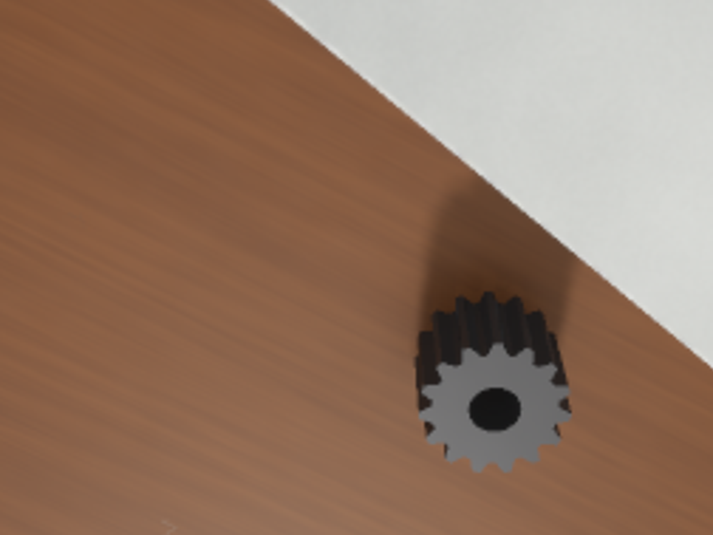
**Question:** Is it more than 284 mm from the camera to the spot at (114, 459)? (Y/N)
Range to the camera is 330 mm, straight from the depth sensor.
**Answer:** Y

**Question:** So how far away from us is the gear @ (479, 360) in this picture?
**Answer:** The depth is 290 mm.

